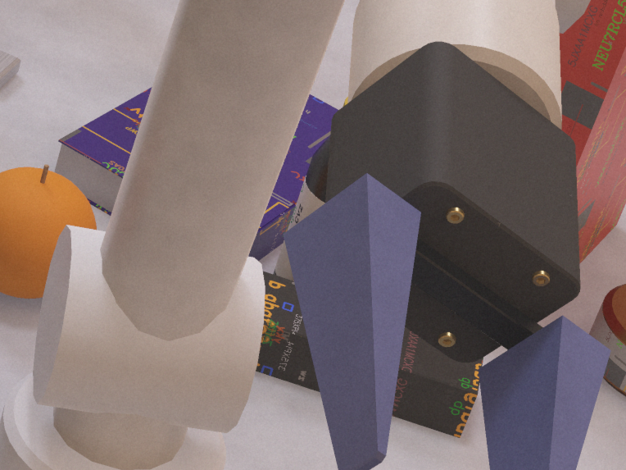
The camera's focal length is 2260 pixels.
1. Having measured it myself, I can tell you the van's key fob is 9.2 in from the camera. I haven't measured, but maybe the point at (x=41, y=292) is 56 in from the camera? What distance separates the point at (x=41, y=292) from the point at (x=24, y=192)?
Roughly 2.1 in in a straight line.
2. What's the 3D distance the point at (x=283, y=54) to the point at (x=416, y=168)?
It's about 10.9 in.
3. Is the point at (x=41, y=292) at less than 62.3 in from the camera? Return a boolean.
true
